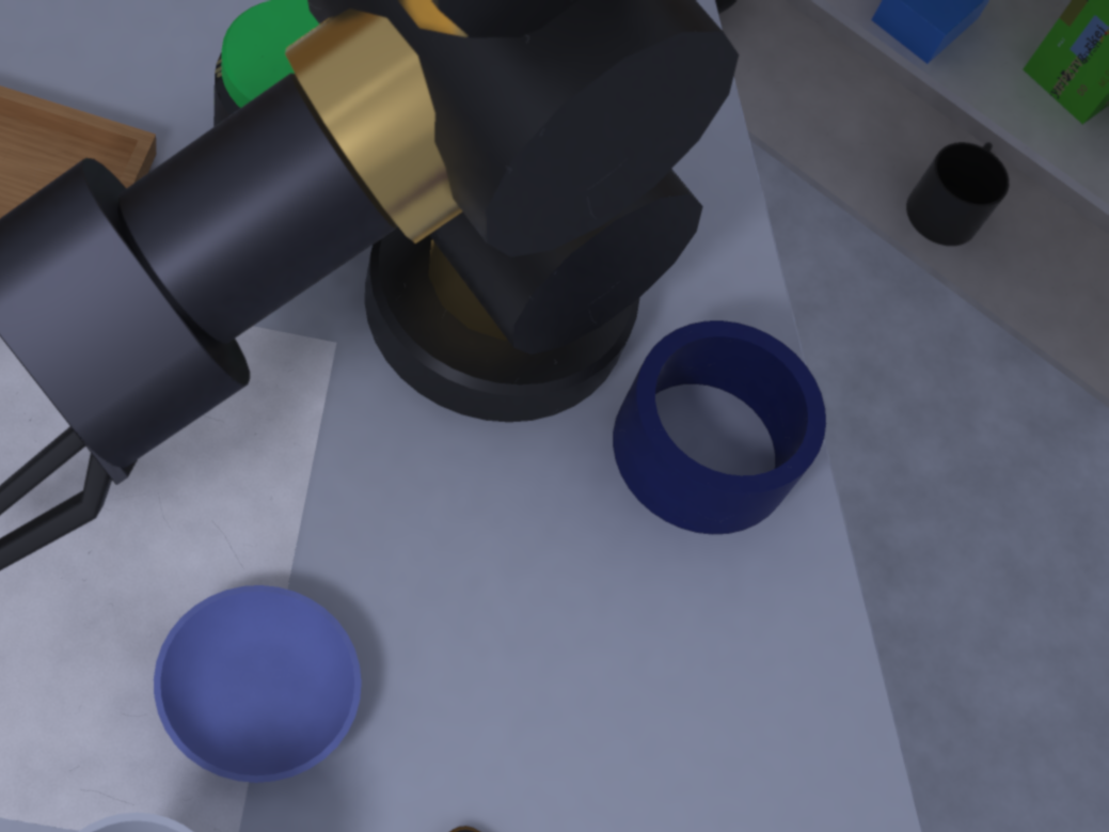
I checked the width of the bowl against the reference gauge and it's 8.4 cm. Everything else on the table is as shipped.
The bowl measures 8.4 cm across.
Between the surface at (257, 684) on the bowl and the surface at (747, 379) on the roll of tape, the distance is 27.4 cm.
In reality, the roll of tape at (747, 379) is 8.5 cm wide.
